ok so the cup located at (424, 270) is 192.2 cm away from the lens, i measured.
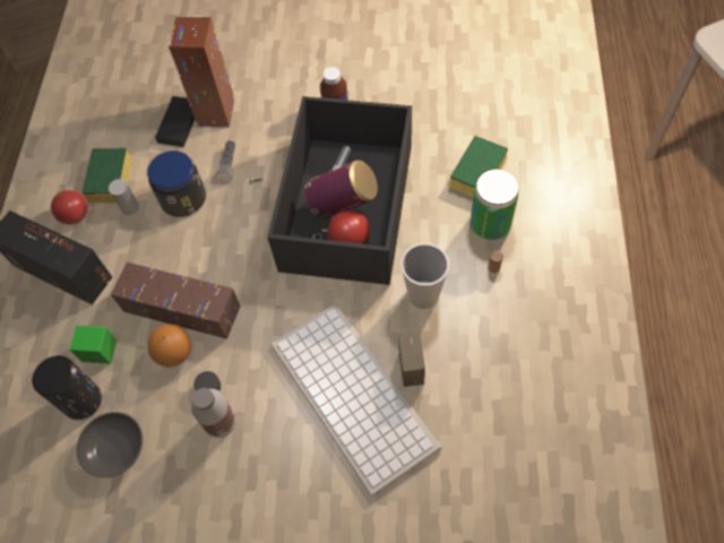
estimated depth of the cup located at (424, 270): 192.2 cm
